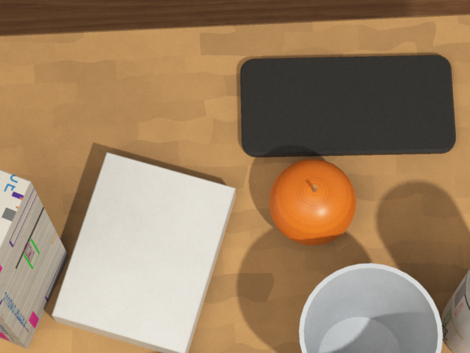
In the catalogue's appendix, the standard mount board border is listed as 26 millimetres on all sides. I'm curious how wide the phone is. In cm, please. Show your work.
Depth ≈ 101.7 cm
Endpoints: (346, 56), (348, 155)
Apparent size = √((348 − 346)² + (155 − 56)²) = 99 px
Focal length ≈ 1400 px
Physical size = depth × apparent size ÷ focal length = 101.7 × 99 ÷ 1400 = 7.2 cm
